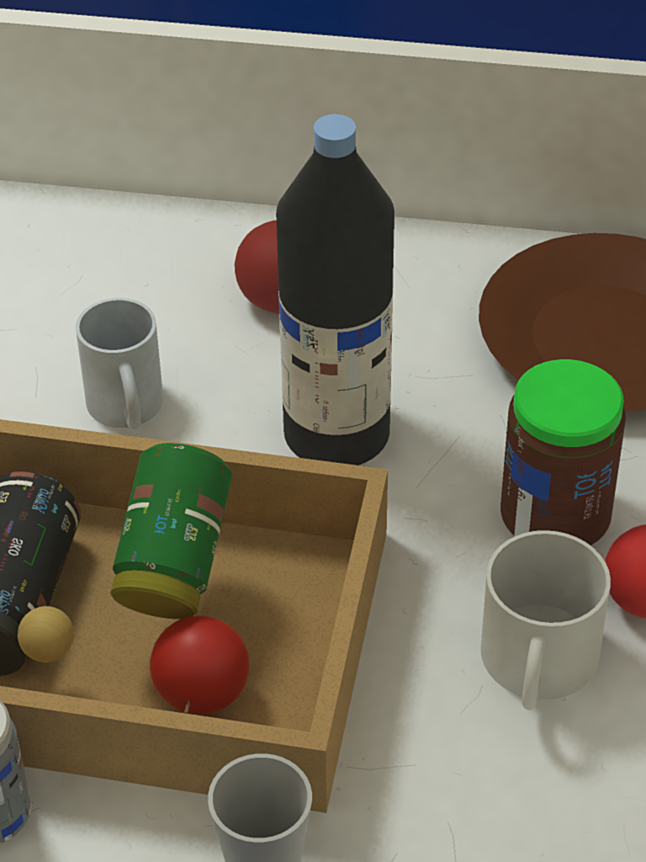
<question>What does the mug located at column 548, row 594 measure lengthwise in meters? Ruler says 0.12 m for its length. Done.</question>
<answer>0.12 m</answer>
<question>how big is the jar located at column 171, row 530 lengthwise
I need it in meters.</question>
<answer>0.12 m</answer>
